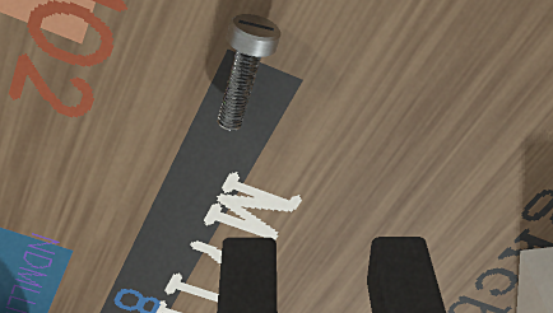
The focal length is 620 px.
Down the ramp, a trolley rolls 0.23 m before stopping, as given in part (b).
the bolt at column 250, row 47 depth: 0.17 m
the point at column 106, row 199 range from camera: 0.225 m
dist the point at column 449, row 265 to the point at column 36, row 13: 0.176 m
